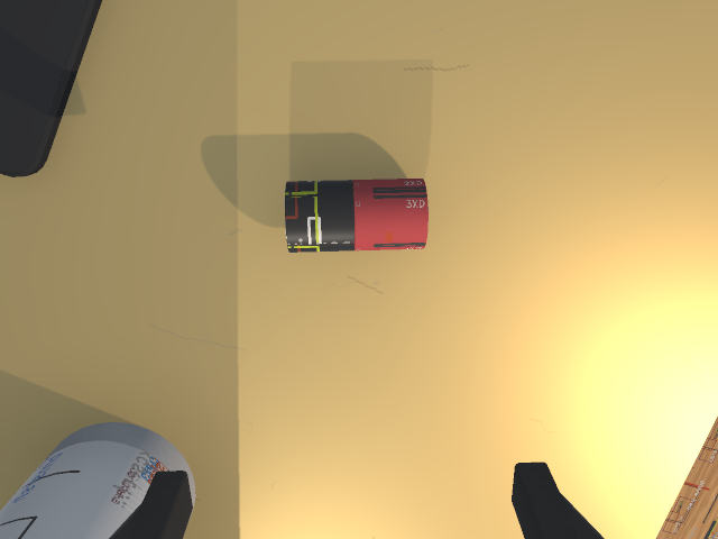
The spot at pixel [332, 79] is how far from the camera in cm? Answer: 21.6 centimetres
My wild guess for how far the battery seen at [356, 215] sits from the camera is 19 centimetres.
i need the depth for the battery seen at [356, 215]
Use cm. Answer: 20.2 centimetres
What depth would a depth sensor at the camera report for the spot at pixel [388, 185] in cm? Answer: 20.7 centimetres
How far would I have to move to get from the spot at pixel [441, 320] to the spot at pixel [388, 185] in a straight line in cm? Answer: 6.5 centimetres
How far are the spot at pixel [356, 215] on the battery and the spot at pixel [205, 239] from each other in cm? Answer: 6.5 centimetres
